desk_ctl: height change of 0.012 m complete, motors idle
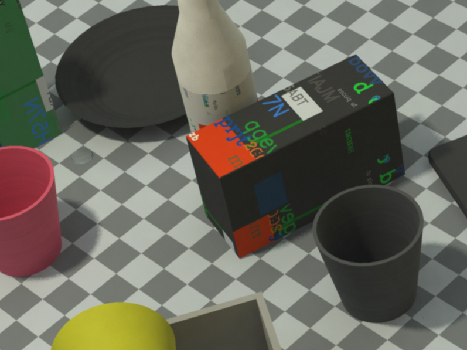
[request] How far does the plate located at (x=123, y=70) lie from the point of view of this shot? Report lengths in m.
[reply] 1.61 m.
